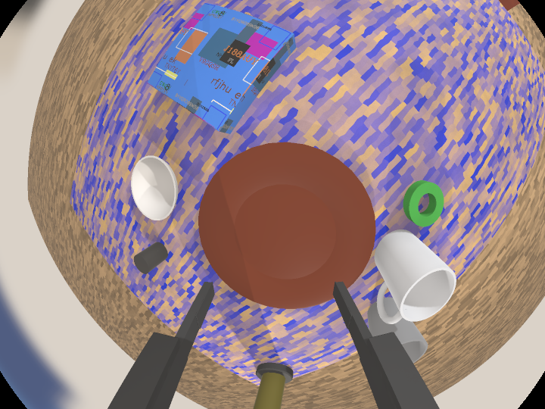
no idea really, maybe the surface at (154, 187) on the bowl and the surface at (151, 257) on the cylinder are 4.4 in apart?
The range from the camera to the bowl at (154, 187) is 11.3 in.
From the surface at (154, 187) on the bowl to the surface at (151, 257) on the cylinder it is 4.6 in.
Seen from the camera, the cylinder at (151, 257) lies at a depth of 11 in.
